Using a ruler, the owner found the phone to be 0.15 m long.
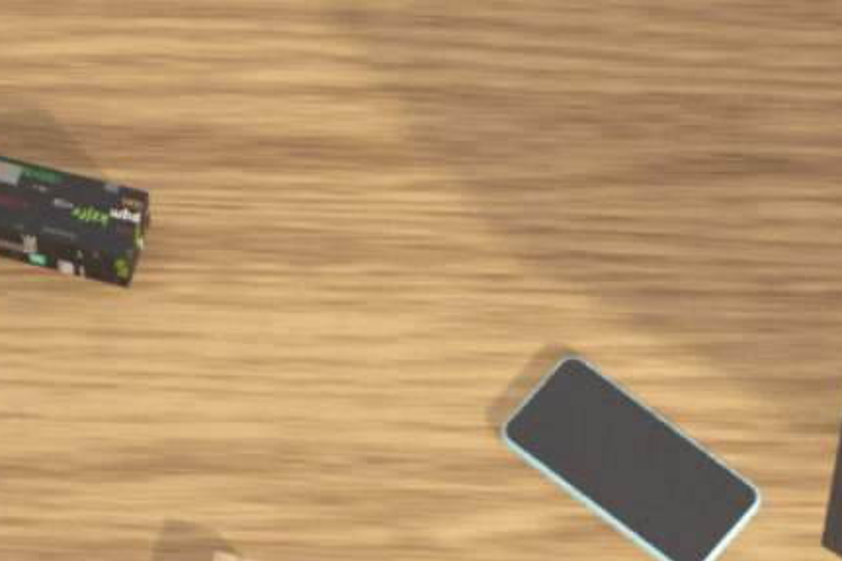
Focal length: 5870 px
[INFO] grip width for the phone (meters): 0.07
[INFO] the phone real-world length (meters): 0.15
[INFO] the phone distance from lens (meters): 3.5
